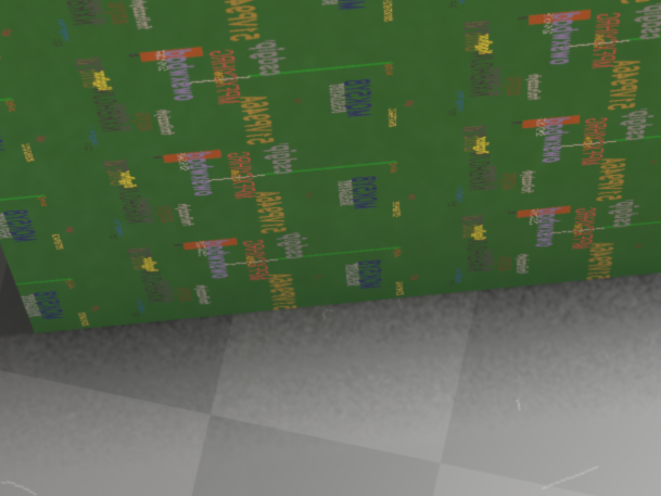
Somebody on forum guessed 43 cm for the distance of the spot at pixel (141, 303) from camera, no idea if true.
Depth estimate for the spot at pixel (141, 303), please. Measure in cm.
95.1 centimeters
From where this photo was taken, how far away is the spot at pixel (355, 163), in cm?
86 centimeters
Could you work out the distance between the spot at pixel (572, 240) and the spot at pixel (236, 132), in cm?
12.2 centimeters
